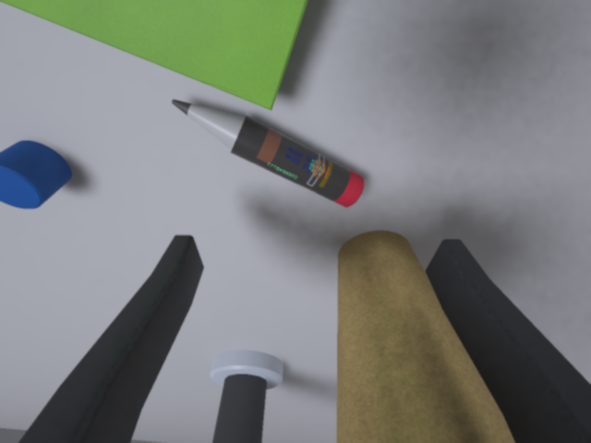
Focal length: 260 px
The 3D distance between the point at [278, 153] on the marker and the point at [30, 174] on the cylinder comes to 12 centimeters.
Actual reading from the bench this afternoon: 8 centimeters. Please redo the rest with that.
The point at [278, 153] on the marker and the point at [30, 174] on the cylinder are 8 centimeters apart.
